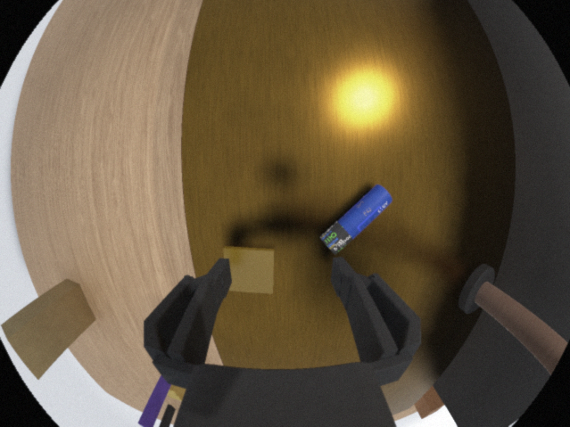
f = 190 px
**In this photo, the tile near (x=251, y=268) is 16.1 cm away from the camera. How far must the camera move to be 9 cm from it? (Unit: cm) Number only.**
7.1

